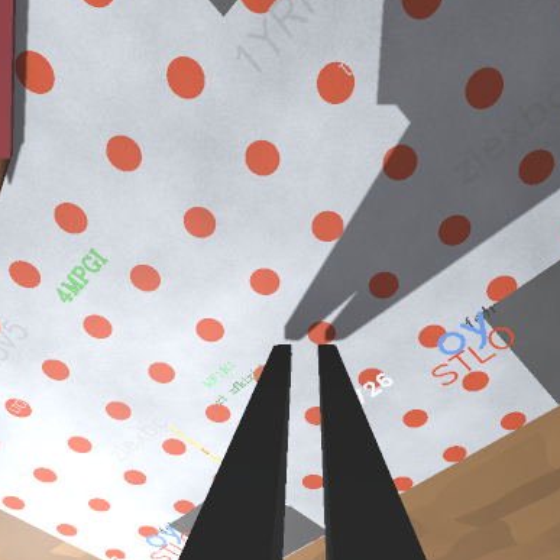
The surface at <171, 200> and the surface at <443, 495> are 19.2 cm apart.
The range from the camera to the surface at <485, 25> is 8.3 cm.
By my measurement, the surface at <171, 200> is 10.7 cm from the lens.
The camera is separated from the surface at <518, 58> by 8 cm.
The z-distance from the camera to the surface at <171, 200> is 10.7 cm.
